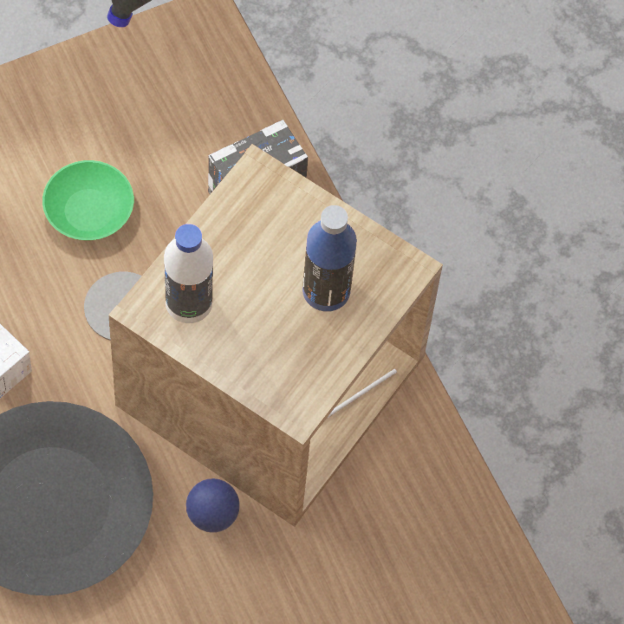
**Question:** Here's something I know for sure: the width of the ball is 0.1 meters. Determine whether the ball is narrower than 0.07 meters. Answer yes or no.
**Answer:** no

